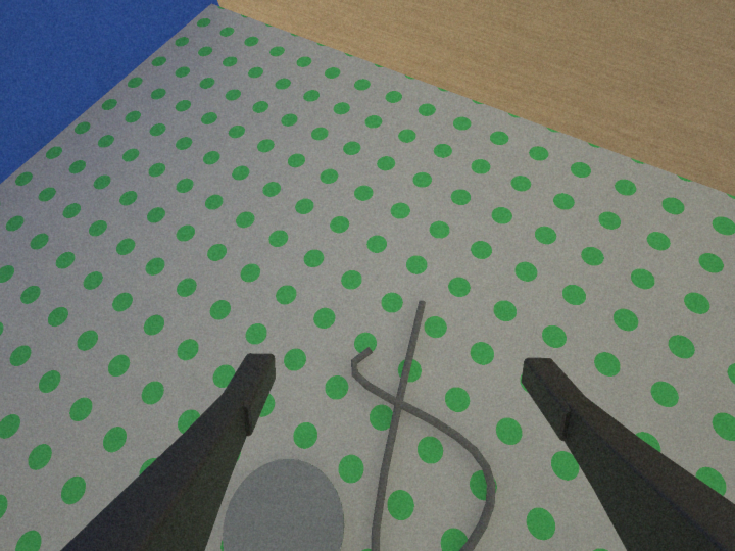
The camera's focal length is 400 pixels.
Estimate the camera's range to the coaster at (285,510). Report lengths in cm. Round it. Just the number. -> 31
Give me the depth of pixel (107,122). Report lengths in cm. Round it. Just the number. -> 51
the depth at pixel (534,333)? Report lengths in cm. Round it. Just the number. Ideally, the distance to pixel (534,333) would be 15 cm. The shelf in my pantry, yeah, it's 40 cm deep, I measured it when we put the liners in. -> 35
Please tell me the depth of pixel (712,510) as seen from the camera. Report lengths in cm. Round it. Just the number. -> 6
